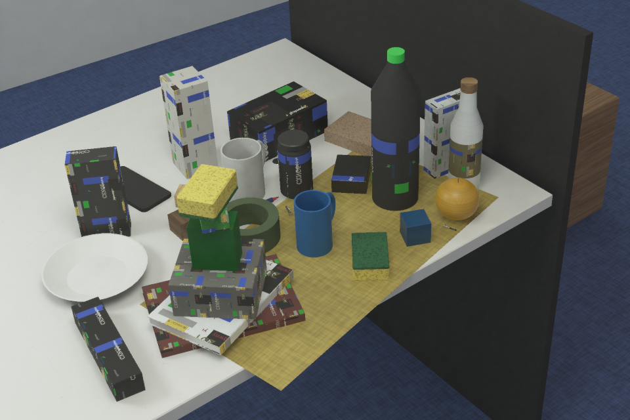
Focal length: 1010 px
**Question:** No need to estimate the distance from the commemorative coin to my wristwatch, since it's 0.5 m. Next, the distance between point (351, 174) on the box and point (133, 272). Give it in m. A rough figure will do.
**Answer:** 0.5

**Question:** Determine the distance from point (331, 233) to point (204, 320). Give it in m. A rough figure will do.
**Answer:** 0.3

